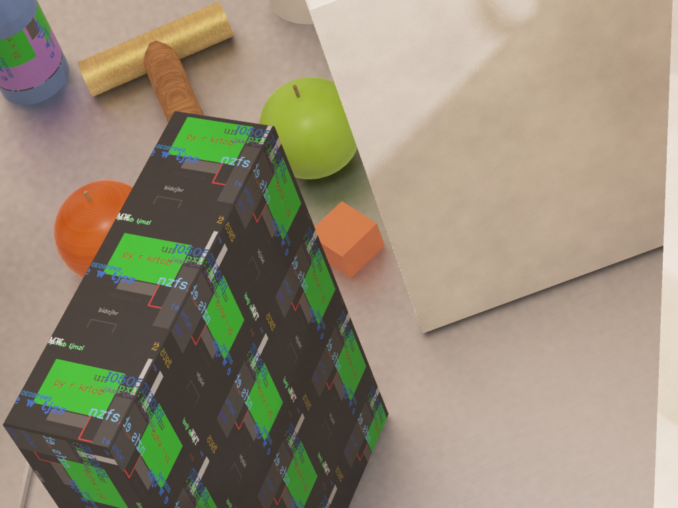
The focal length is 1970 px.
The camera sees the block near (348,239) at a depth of 124.9 cm.
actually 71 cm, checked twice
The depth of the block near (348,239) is 71 cm.
